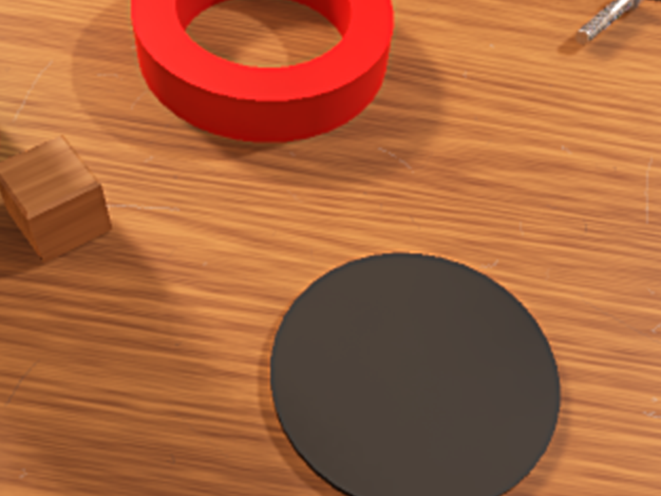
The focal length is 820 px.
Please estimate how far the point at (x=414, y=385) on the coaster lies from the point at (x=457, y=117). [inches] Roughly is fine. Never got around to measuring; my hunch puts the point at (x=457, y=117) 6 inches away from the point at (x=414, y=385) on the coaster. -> 5
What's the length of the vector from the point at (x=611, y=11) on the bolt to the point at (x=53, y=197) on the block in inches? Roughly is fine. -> 11
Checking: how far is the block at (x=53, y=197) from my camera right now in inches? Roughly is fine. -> 11
